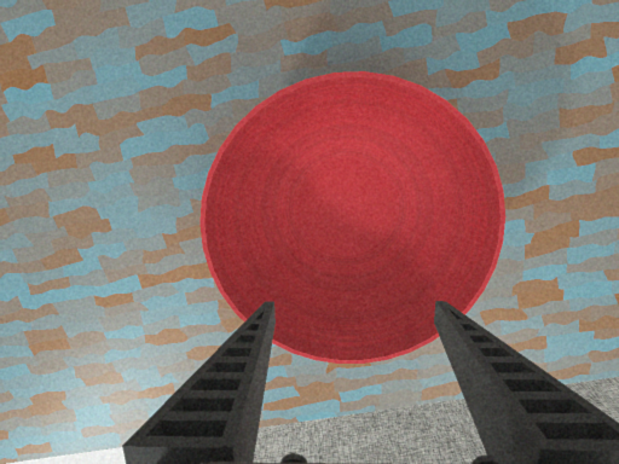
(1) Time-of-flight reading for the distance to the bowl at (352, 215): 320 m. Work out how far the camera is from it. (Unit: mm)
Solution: I think there's been a mix-up: it looks like 315 millimeters, not 320 m.
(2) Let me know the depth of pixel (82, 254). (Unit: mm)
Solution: 338 millimeters.
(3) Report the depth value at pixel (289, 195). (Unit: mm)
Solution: 311 millimeters.
